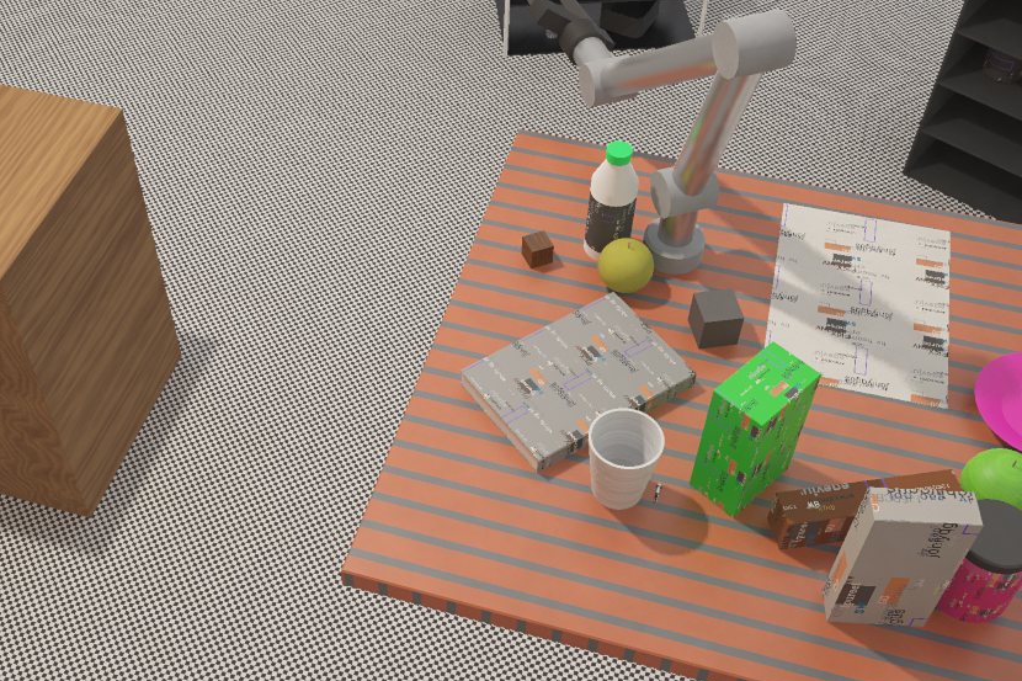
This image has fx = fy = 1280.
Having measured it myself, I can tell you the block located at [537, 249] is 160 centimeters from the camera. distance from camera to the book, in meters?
1.48 m
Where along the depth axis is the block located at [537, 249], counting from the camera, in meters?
1.6 m
